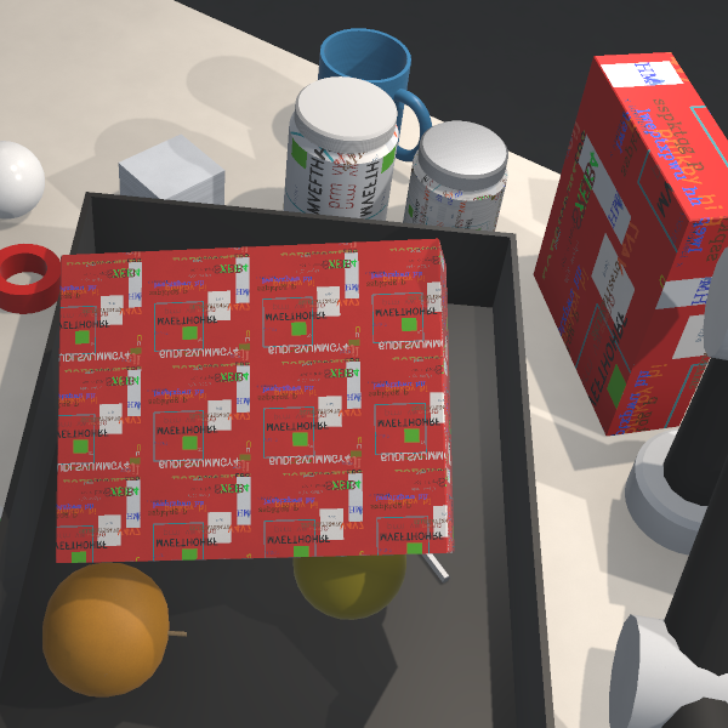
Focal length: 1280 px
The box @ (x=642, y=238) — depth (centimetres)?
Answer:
Somewhere near 80.6 cm.
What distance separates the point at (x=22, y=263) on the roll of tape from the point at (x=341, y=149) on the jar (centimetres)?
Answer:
About 24.5 cm apart.
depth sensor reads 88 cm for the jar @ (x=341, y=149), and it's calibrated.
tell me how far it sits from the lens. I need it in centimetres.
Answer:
That's given as 88 cm.
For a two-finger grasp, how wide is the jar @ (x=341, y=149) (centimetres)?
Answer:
7.6 cm wide.
